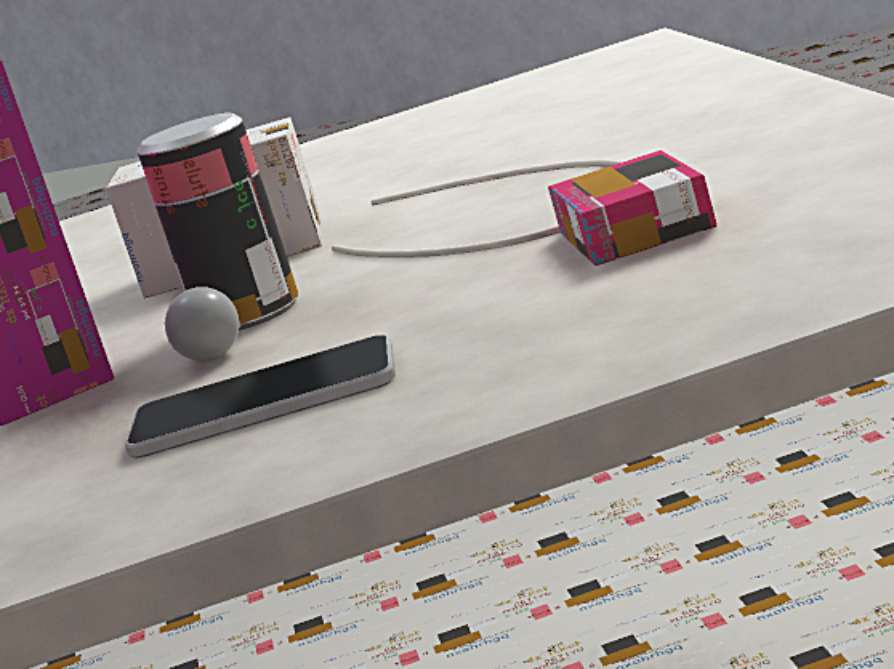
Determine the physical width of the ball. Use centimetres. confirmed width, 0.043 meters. 4.3 cm
